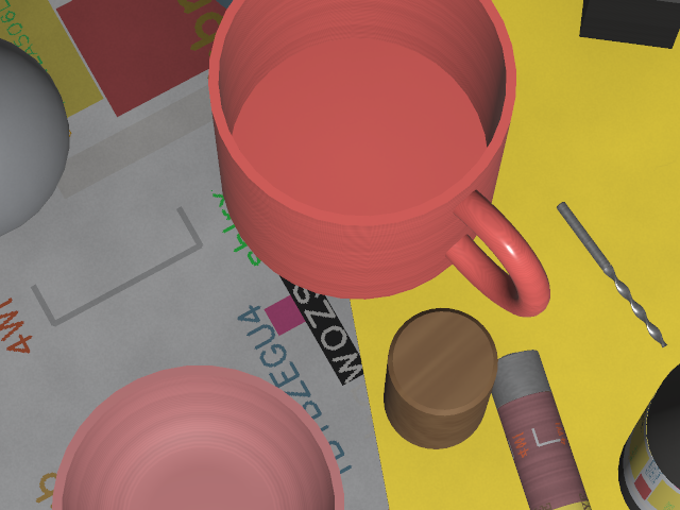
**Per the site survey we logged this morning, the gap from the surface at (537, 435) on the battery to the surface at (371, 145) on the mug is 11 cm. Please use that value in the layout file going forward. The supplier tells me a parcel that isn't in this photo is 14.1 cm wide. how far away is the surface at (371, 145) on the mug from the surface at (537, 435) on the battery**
A string stretched from the surface at (537, 435) on the battery to the surface at (371, 145) on the mug would measure 11 cm.

